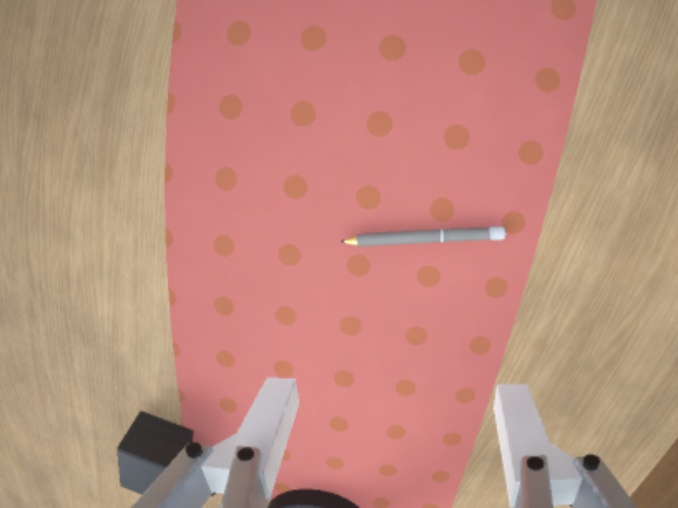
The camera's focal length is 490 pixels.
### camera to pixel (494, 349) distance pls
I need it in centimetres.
28.5cm from the camera.

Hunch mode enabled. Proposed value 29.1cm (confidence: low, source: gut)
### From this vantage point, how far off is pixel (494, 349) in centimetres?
Pixel (494, 349) sits about 28.5cm away.

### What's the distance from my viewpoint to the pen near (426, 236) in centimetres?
Its depth is about 25.7cm.

